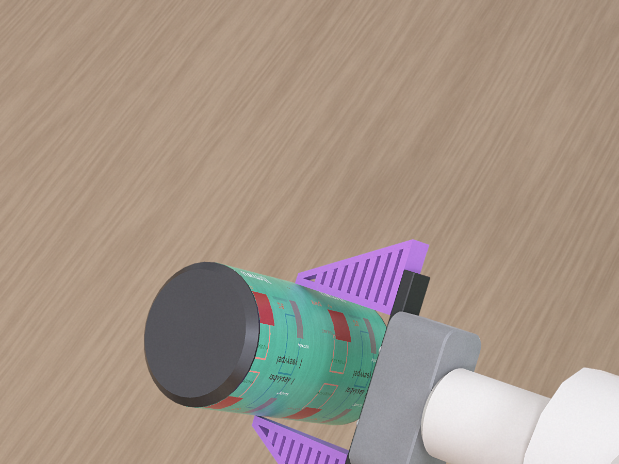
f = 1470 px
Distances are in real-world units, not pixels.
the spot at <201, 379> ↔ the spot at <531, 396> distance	14.5 cm
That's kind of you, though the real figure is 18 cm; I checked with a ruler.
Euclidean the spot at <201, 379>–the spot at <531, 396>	18 cm
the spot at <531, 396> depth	77 cm
